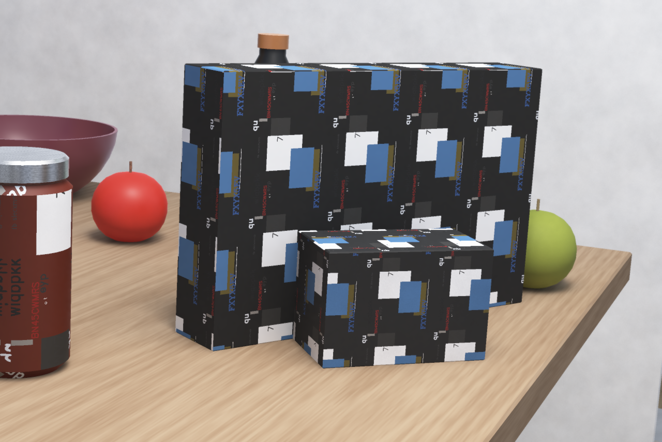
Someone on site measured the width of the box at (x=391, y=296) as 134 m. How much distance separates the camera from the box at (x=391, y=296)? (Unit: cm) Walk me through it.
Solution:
134 m can't be right, so I'll go by the picture.
Actual size ≈ 13.4 cm
Edge pixels: (294, 299), (489, 296)
Size in the image = √((489 - 294)² + (299 - 296)²) = 195 px
Focal length ≈ 1290 px
Distance from the camera = focal length · actual size / size in the image = 1290 · 13.4 / 195 = 88.6 cm
